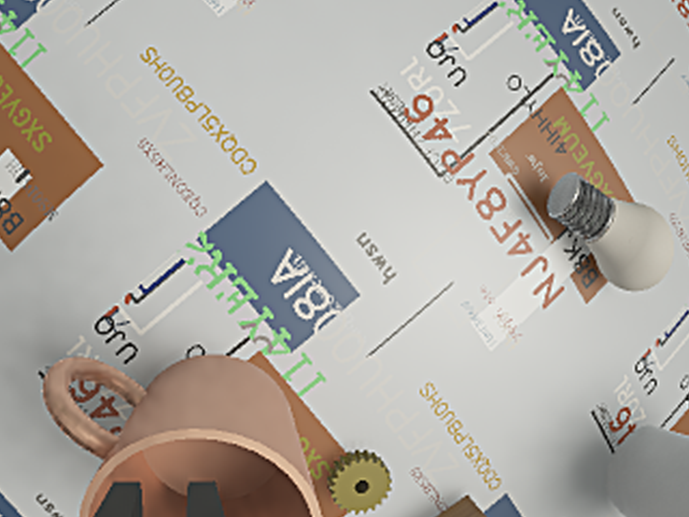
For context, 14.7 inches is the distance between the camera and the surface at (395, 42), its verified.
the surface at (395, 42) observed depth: 14.7 inches
